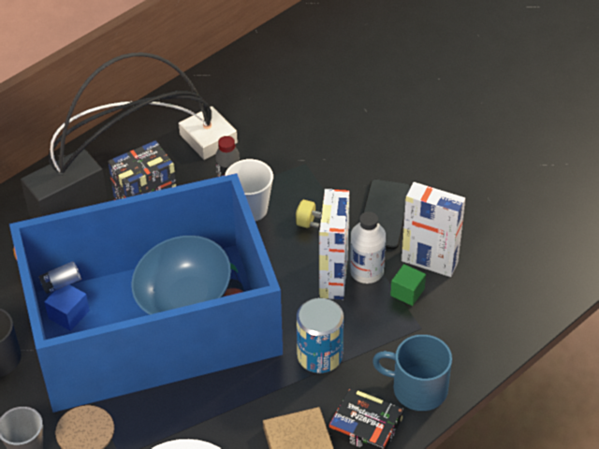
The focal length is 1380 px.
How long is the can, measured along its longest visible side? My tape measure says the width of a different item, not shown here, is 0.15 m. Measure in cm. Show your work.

Depth ≈ 221.2 cm
Opposite edges: (320, 298), (320, 372)
Apparent span = 372 - 298 = 74 px
Physical span = depth · apparent span / focal length = 221.2 · 74 / 1380 = 11.9 cm
